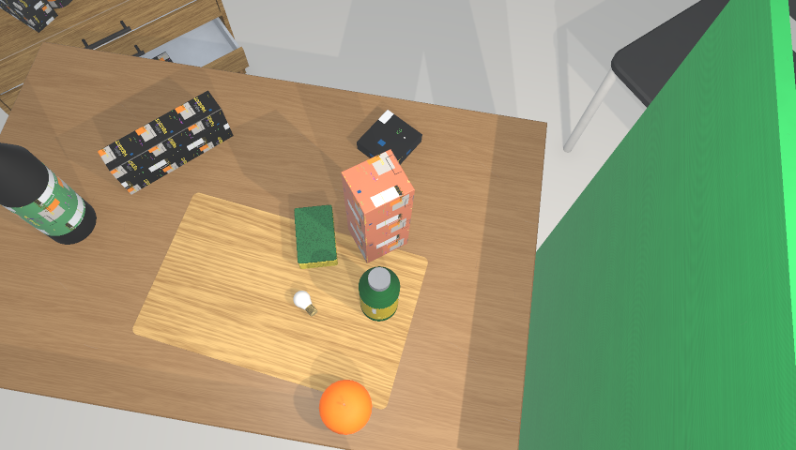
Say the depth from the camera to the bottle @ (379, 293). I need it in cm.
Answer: Around 81.6 cm.
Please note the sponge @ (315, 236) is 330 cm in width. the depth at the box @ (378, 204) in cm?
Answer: Around 76.2 cm.
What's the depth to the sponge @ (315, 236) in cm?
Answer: Around 93.1 cm.
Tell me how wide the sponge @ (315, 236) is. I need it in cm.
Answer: 330 cm can't be right. It looks like about 6 cm.
